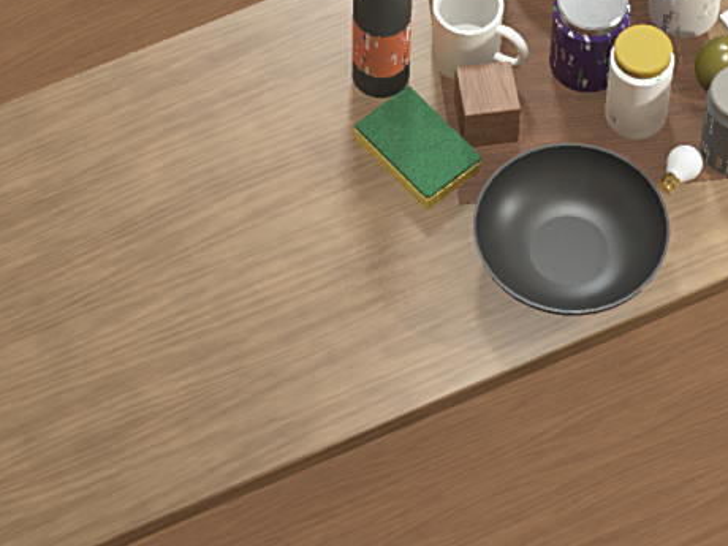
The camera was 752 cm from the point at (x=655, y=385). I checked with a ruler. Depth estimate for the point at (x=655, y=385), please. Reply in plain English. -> The stated value is 752 cm.
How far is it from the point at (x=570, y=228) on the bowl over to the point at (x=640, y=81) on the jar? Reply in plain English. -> I get 22 cm.
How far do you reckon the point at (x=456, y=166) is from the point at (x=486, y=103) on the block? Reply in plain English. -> 9 cm
